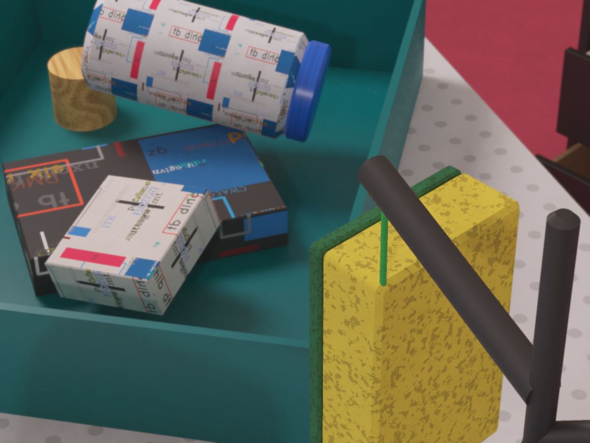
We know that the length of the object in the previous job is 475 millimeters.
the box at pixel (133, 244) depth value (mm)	833
